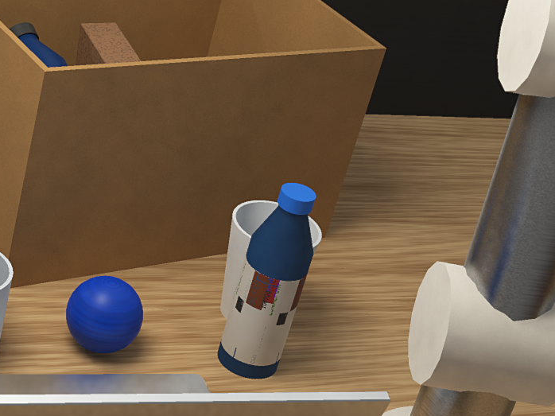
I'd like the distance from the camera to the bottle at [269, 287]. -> 4.1 ft or so.
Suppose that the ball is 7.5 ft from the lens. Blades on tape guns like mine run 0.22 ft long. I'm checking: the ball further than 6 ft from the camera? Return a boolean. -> True
